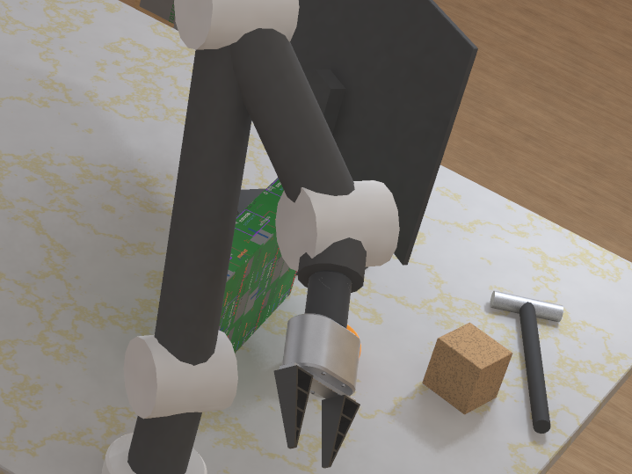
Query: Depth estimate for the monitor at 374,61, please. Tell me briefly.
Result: About 284 centimeters from the camera.
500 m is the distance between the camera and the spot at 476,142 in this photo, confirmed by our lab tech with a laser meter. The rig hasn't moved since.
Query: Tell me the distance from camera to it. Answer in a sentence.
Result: That 500 m doesn't fit this picture. I'd estimate 502 centimeters.
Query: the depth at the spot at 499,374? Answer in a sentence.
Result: It's roughly 280 centimeters from the lens.
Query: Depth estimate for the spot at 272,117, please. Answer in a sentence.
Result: It's 221 centimeters away.
